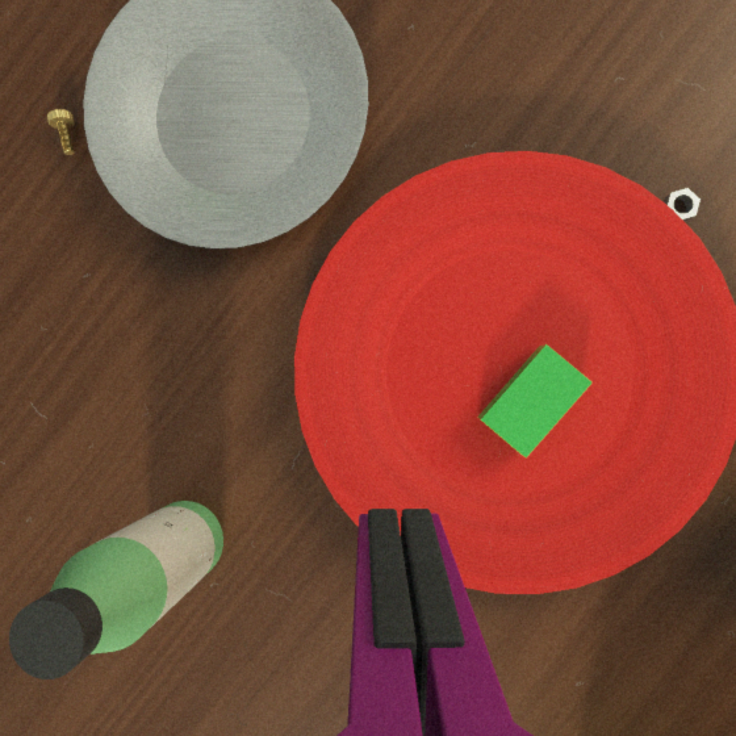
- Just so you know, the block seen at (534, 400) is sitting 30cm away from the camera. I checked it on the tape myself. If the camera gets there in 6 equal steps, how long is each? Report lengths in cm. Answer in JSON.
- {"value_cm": 5}
